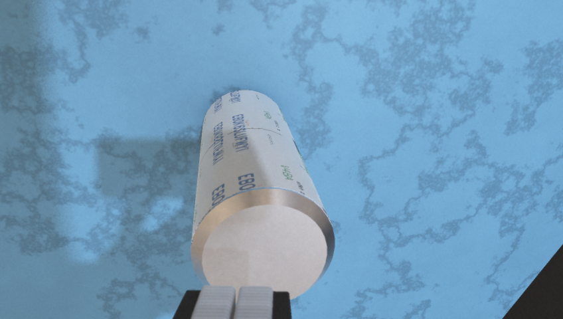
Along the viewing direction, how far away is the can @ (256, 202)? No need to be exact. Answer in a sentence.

The depth is 14 cm.

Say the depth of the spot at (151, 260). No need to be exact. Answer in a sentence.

The spot at (151, 260) sits about 30 cm away.

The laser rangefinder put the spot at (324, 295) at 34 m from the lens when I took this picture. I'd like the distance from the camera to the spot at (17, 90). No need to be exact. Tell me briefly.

Roughly 24 cm.

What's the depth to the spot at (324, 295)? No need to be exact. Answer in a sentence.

I think there's been a mix-up: it looks like 34 cm, not 34 m.

